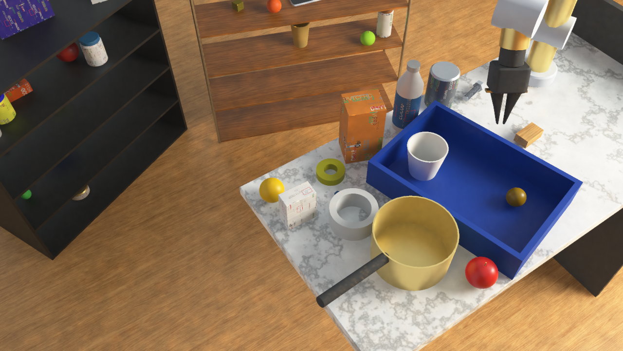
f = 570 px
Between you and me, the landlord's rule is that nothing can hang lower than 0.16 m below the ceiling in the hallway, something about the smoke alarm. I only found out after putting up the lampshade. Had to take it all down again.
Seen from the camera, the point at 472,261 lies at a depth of 1.12 m.
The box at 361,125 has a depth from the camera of 1.25 m.
